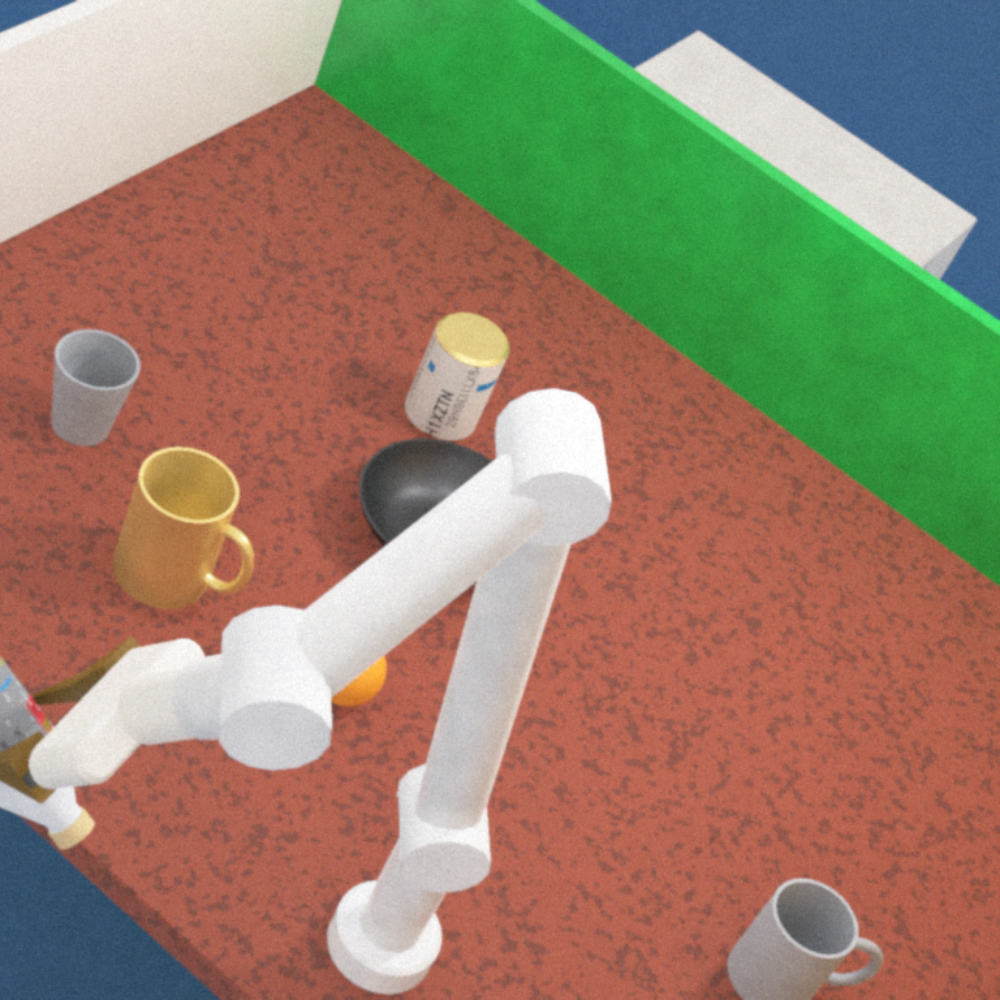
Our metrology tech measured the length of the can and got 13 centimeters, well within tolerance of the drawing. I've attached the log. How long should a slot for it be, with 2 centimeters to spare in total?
15 centimeters
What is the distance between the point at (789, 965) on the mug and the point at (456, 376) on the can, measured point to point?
66 centimeters
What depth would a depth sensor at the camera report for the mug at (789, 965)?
176 centimeters
